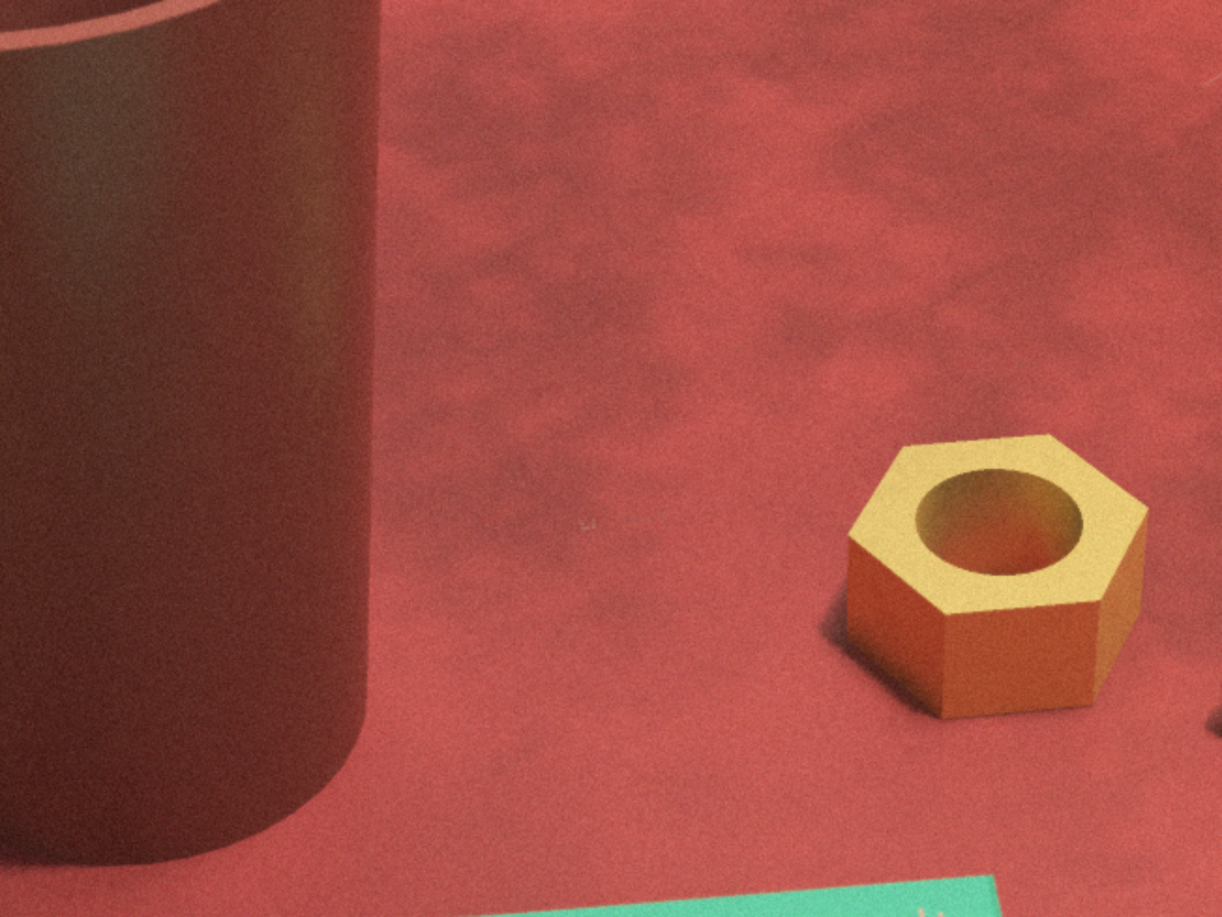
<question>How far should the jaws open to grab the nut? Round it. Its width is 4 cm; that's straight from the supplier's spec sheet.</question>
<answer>4 cm</answer>
